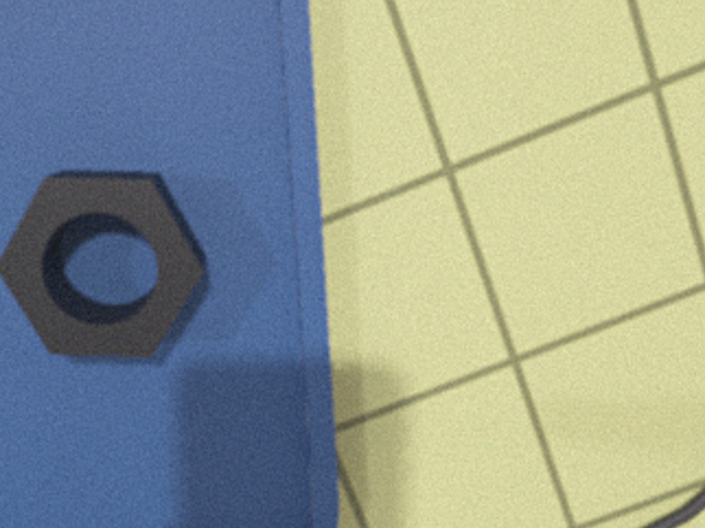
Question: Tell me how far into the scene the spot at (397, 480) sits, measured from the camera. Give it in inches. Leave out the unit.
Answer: 8.9

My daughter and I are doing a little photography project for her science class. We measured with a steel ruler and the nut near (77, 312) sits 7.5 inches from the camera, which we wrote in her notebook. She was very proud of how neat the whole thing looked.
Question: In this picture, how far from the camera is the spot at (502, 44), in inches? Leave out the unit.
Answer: 8.3

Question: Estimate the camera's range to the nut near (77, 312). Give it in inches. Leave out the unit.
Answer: 7.5

